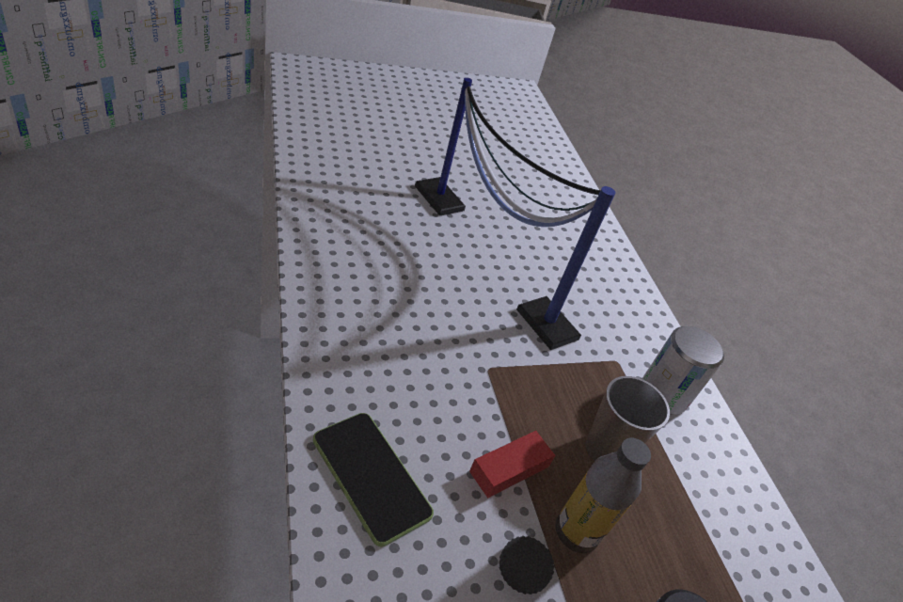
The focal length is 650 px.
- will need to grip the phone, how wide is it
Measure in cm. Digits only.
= 7.5
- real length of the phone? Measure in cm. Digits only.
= 15.5
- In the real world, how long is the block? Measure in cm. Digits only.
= 9.9
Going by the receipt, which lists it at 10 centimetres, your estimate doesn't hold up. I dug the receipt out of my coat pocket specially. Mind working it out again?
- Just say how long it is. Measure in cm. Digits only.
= 10
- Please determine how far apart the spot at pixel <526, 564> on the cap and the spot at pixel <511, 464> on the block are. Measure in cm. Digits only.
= 11.4
